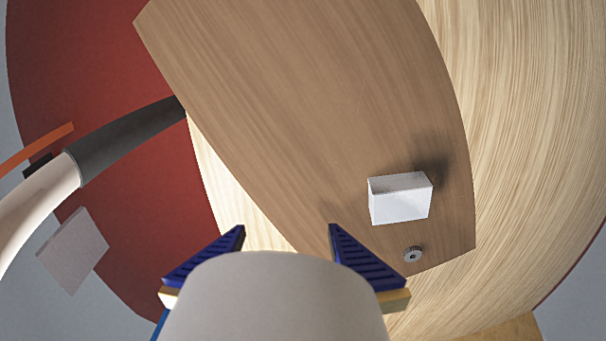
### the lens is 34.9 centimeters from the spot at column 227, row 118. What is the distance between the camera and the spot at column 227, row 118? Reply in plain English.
It's 34.9 centimeters away.

